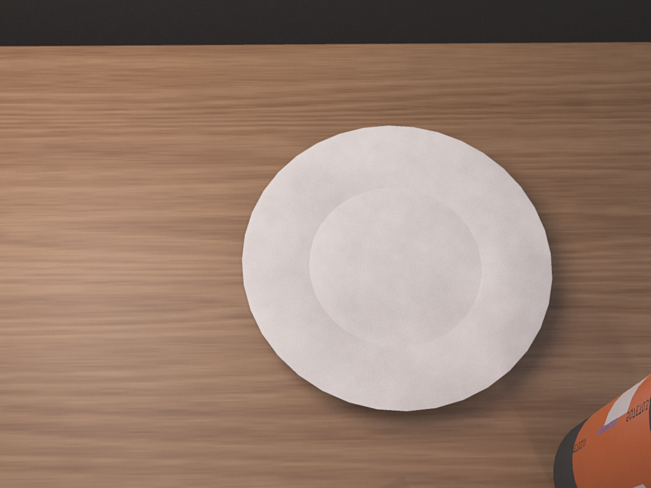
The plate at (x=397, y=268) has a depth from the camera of 20 inches.
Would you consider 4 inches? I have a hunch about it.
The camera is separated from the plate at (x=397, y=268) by 20 inches.
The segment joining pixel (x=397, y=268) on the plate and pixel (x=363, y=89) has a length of 6 inches.
